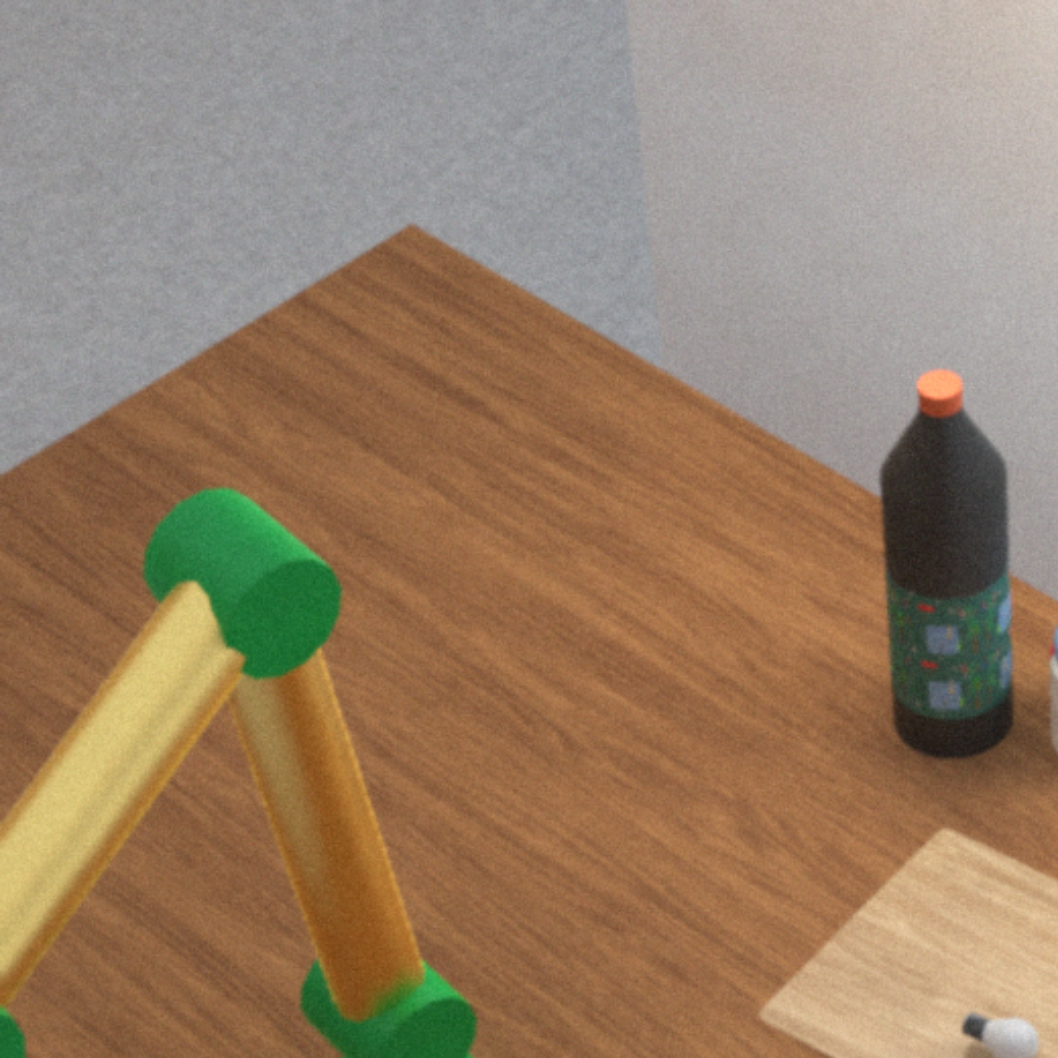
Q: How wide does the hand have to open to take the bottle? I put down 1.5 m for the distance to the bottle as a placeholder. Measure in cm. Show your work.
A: Depth ≈ 288.9 cm
Endpoints: (885, 567), (1007, 562)
Apparent span = √((1007 - 885)² + (567 - 562)²) = 122 px
Focal length ≈ 4150 px
Real span = depth · apparent span / focal length = 288.9 · 122 / 4150 = 8.5 cm
